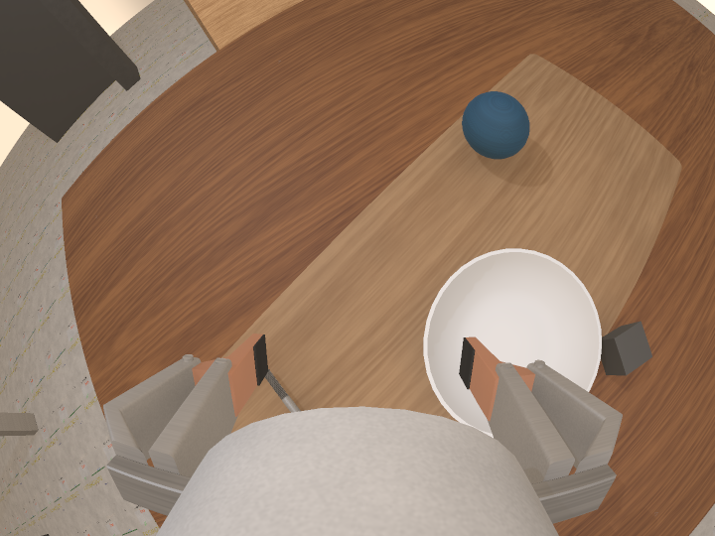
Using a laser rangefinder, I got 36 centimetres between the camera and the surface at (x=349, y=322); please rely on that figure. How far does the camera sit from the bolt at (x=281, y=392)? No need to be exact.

34 centimetres from the camera.

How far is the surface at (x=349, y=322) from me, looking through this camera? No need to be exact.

I'll go with the given 36 centimetres.

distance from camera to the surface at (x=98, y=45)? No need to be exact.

It's 166 centimetres away.

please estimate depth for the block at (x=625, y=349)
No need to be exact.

It's 25 centimetres away.

